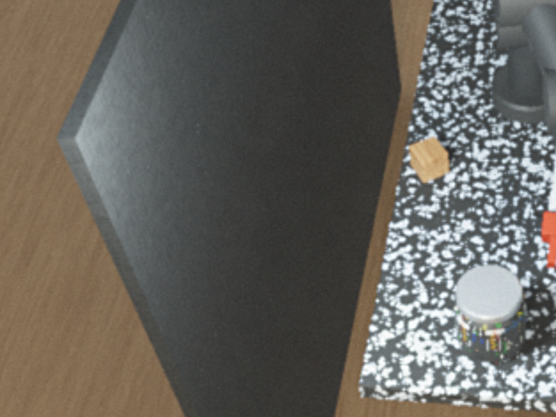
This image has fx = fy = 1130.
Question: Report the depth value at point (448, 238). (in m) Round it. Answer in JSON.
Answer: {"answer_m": 1.6}

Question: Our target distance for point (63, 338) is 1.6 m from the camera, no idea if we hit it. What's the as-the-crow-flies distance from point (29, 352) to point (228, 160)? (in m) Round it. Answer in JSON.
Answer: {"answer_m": 1.2}

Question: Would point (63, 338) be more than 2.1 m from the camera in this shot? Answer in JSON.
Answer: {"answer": true}

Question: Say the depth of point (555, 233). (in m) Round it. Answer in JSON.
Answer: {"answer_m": 1.4}

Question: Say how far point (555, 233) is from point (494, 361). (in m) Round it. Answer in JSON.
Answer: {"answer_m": 0.2}

